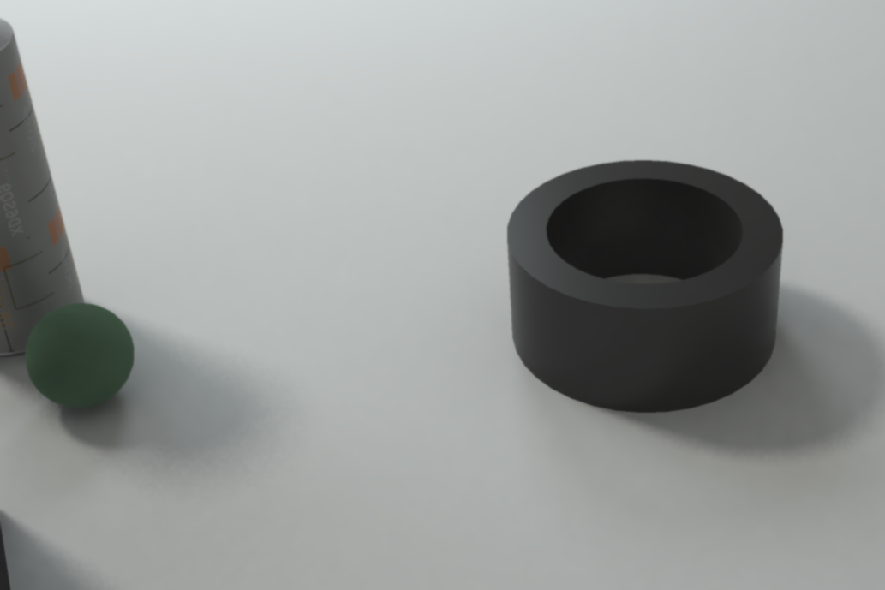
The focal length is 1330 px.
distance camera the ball 491 millimetres
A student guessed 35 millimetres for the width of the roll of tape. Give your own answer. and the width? 102 millimetres
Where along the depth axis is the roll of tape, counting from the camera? 476 millimetres
